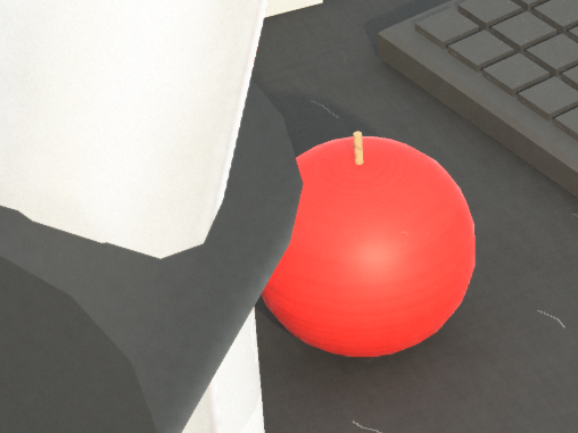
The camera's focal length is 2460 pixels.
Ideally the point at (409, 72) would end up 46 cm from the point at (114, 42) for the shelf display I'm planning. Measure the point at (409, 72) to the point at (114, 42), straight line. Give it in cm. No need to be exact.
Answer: 41
